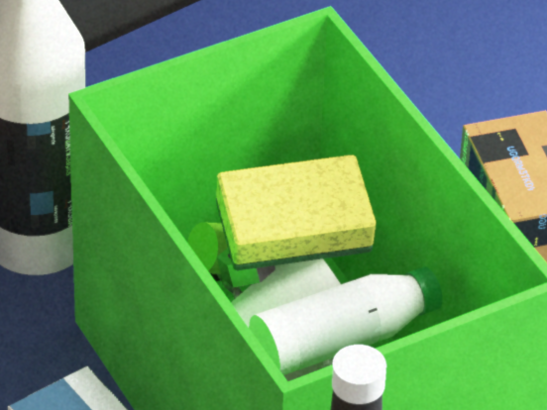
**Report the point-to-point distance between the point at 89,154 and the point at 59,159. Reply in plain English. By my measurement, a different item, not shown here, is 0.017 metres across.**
Around 0.12 metres, point to point.

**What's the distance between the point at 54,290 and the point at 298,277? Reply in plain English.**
Estimated: 0.25 metres.

